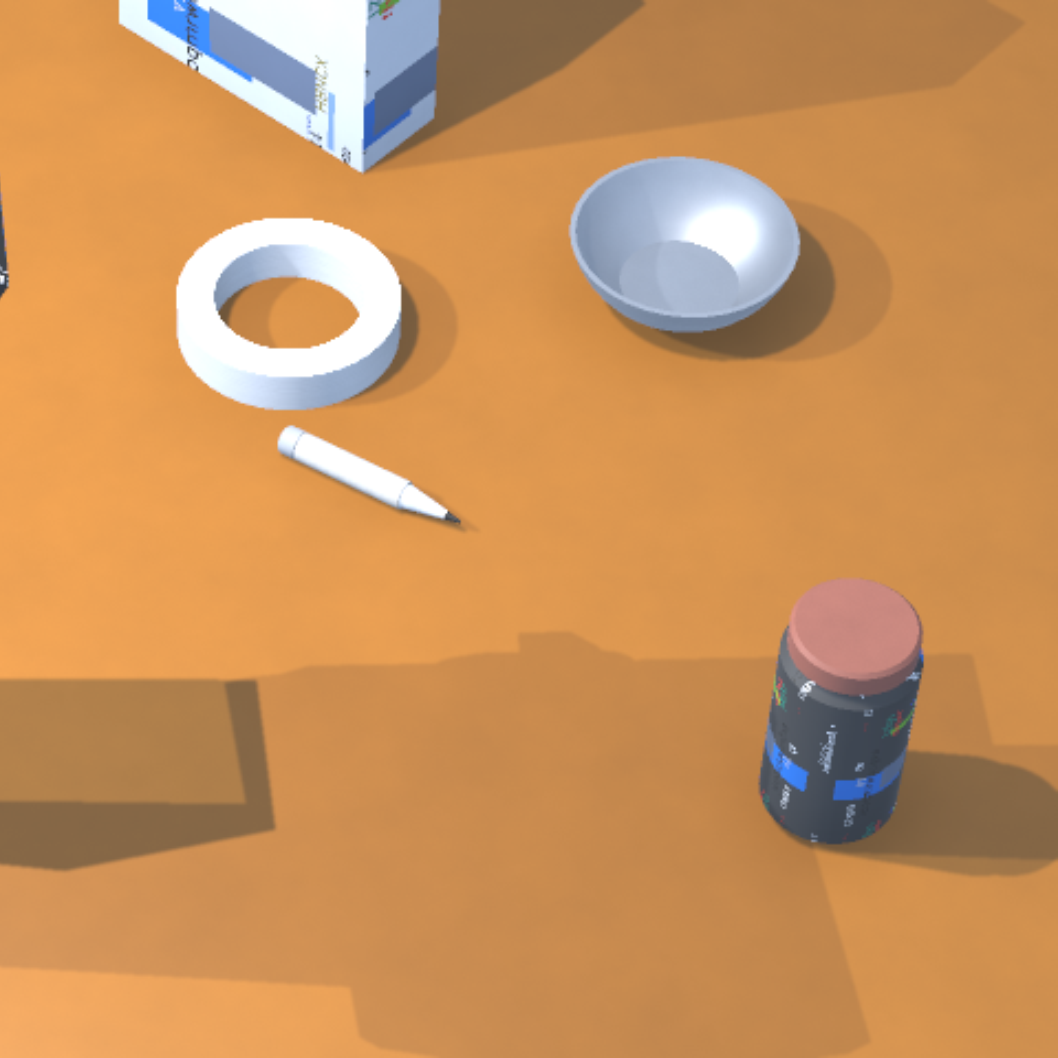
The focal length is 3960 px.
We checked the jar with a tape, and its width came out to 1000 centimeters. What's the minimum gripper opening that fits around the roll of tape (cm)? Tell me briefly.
Close to 11 centimeters.
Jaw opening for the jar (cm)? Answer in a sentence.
About 6 centimeters, going by the photo. Is 1000 centimeters a typo?
